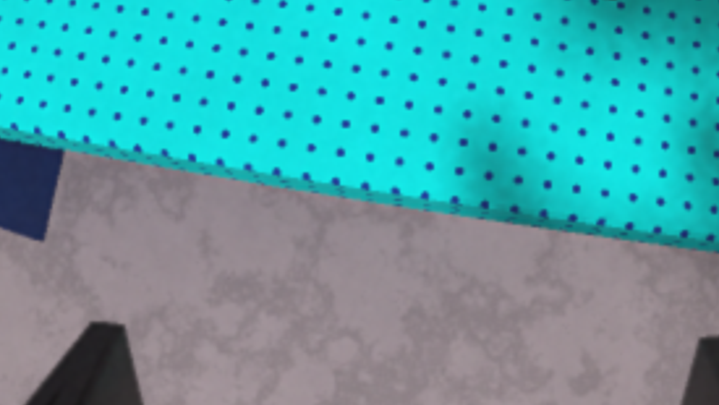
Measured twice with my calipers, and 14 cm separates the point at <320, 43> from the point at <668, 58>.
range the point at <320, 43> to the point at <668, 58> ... 14 cm.
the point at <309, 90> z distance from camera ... 31.2 cm.
